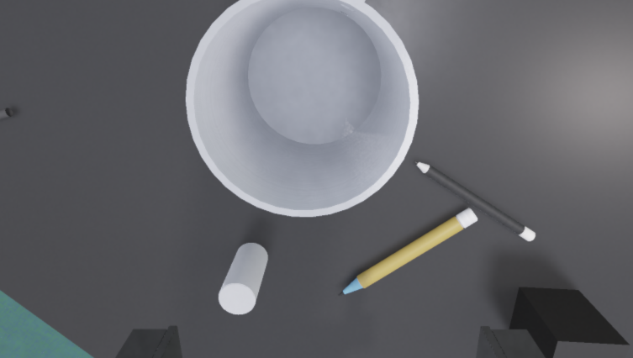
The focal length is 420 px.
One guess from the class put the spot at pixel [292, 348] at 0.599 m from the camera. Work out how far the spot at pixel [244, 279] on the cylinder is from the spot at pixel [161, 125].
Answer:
Estimated: 0.115 m.
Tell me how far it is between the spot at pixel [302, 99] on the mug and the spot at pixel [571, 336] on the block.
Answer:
I'd say 0.223 m.
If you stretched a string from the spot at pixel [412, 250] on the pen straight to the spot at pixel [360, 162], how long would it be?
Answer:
Around 0.113 m.
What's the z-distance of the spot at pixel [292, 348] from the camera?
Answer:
Around 0.338 m.
